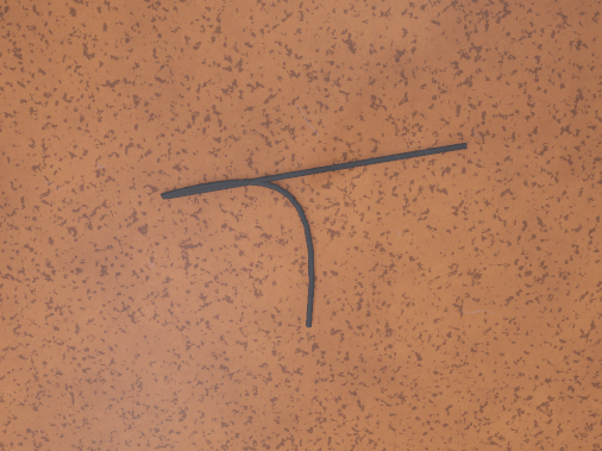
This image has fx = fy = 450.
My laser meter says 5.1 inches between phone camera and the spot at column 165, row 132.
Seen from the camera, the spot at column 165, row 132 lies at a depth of 5.1 inches.
